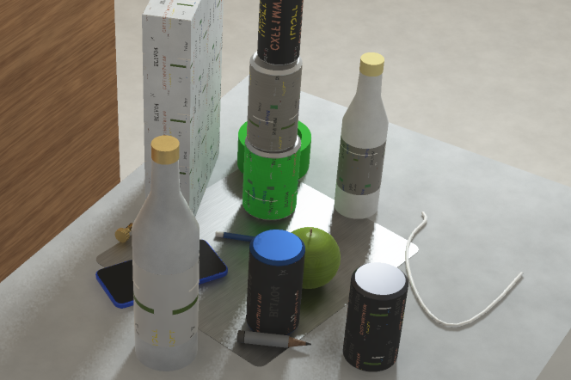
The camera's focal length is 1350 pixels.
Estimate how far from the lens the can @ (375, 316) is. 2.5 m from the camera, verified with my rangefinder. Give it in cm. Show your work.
Depth ≈ 250.0 cm, as given
No estimate is needed, so the answer is 250.0 cm.
